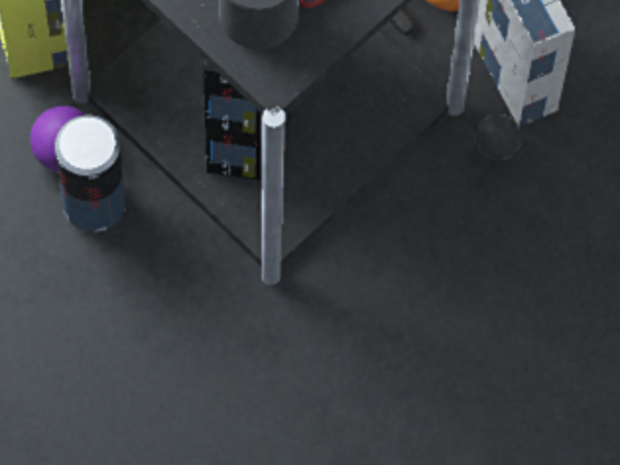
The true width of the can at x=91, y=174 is 0.05 meters.
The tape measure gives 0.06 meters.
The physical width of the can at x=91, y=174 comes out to 0.06 meters.
